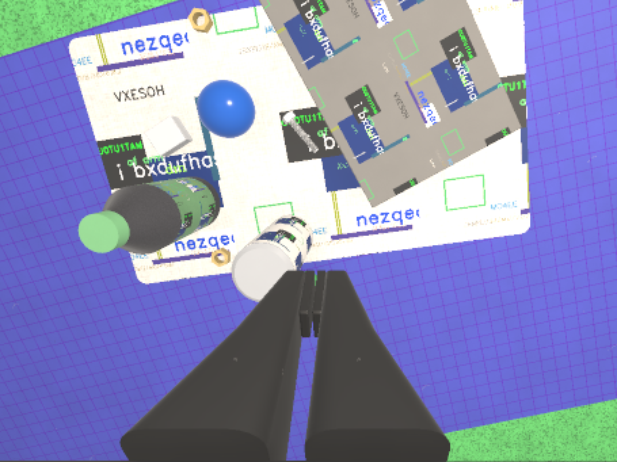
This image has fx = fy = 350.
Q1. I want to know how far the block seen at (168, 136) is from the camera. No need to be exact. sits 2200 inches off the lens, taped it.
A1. That 2200 inches doesn't fit this picture. I'd estimate 16 inches.

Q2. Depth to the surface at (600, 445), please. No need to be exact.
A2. 43 inches

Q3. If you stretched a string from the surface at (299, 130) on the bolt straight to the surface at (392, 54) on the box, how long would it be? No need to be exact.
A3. 5 inches

